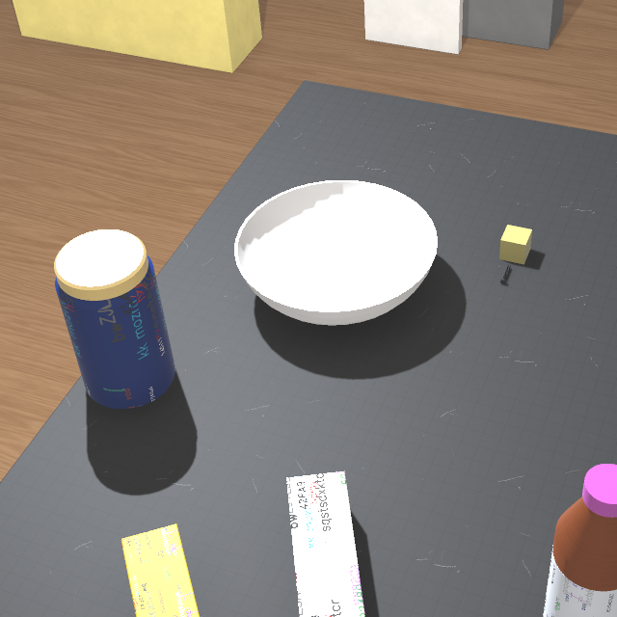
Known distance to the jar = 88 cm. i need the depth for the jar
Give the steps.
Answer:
Distance from the camera ~ 88.0 cm (given)
So the depth is 88.0 cm.
